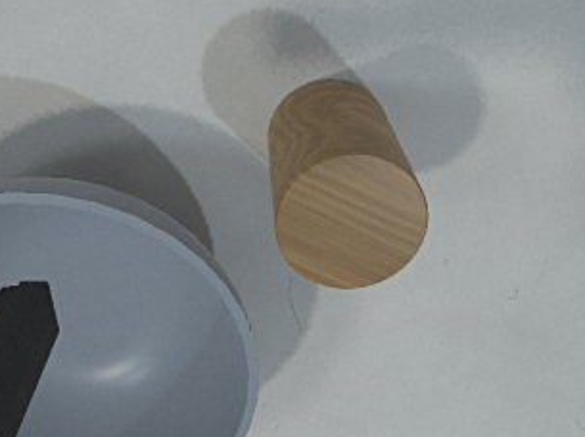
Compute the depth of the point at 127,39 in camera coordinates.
roughly 23.6 centimetres
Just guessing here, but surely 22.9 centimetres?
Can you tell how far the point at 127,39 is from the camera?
roughly 23.6 centimetres
